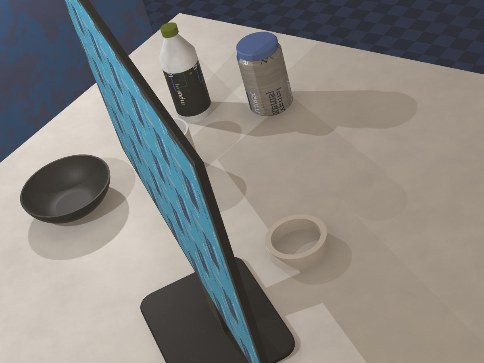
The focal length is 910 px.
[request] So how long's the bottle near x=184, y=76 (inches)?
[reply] 7.6 inches or so.
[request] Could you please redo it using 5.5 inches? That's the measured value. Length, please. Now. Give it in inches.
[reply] 5.5 inches.
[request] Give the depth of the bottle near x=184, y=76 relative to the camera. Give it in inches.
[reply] It's 45.9 inches away.
